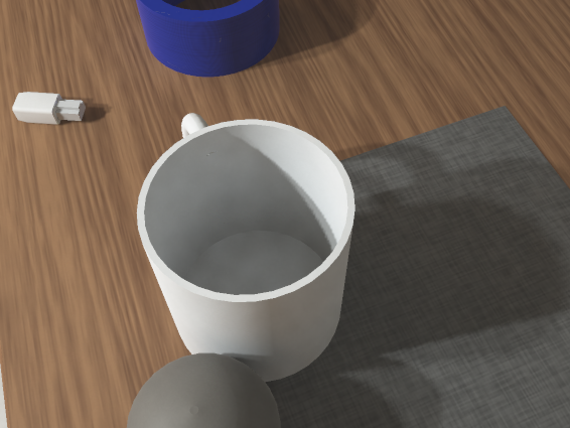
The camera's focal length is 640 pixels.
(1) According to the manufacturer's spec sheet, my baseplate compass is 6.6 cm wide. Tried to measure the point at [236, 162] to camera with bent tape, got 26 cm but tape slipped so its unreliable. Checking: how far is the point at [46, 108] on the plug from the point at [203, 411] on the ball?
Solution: 24.4 cm
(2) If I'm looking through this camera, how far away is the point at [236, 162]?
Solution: 31.3 cm
